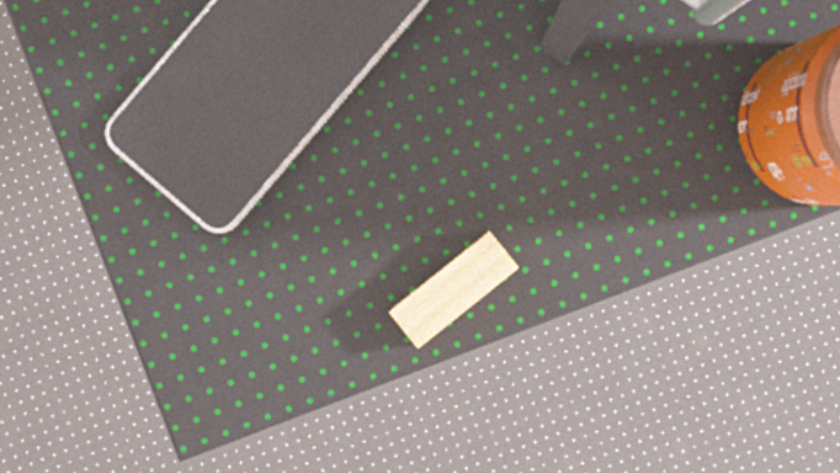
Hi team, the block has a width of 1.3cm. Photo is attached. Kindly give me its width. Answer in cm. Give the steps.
Actual size ≈ 1.3 cm, as given
Answer: 1.3 cm
